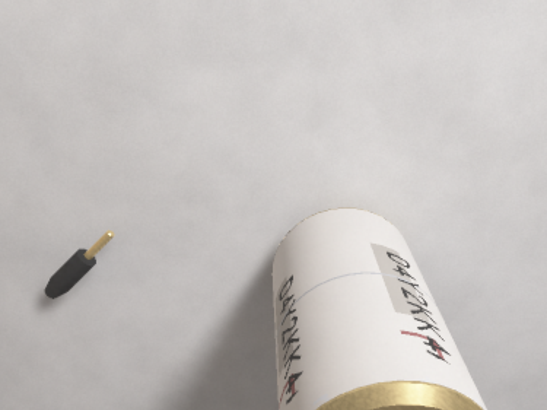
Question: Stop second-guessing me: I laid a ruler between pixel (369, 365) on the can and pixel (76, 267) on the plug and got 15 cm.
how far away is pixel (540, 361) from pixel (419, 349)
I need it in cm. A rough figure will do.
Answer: Roughly 17 cm.

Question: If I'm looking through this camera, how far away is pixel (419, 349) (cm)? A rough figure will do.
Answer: Roughly 17 cm.

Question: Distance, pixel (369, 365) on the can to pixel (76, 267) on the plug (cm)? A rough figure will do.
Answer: 15 cm.

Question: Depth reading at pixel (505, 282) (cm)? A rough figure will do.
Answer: Roughly 28 cm.

